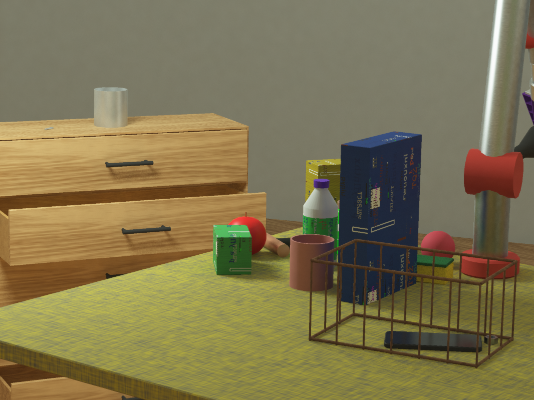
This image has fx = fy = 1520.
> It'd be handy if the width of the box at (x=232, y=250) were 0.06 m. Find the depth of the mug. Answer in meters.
2.73 m.
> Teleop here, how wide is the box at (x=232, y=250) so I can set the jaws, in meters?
0.07 m.
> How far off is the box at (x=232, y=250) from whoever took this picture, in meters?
2.83 m.
